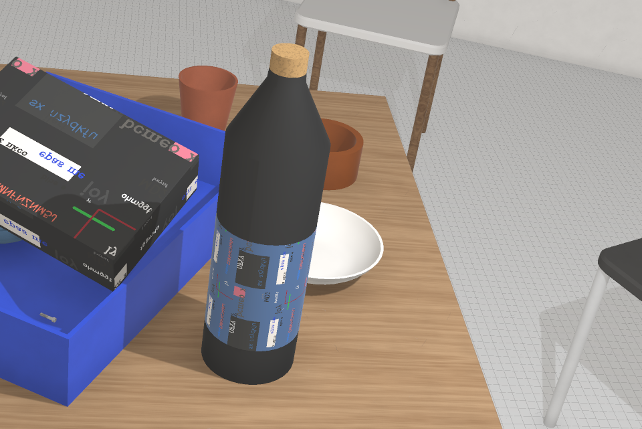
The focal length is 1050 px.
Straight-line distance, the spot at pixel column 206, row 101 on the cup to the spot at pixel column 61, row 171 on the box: 11.8 inches.
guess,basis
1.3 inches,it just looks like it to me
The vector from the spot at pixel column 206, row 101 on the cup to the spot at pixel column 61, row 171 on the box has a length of 11.8 inches.
